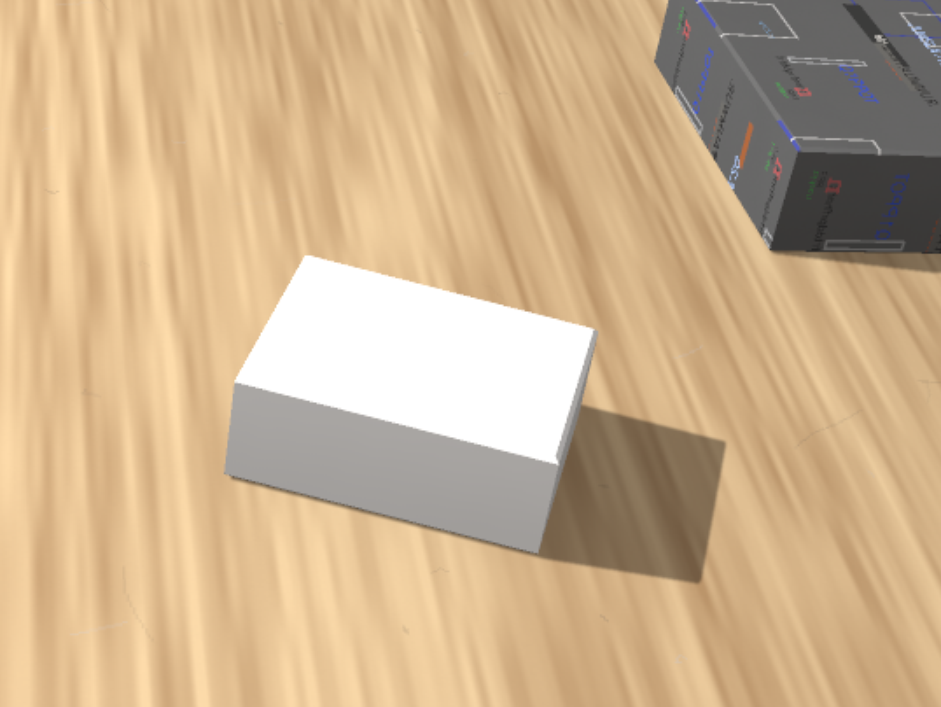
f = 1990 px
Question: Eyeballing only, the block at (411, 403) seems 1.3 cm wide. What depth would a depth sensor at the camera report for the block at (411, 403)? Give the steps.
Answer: Actual size ≈ 5.5 cm
Opposite edges: (247, 360), (569, 442)
Apparent size = √((569 - 247)² + (442 - 360)²) = 332 px
Distance = focal length × actual size / apparent size = 1990 × 5.5 / 332 = 33.0 cm
